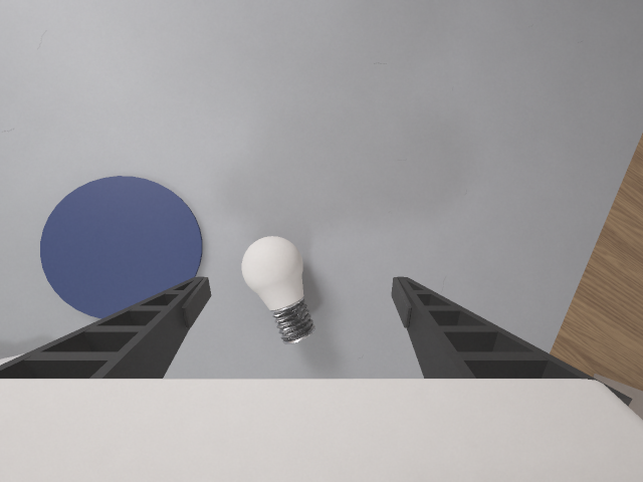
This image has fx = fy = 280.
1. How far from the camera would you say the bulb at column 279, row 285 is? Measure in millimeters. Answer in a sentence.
That's 185 millimetres.
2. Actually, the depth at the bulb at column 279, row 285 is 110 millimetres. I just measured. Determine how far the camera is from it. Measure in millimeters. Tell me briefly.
According to the information above, 110 millimetres.
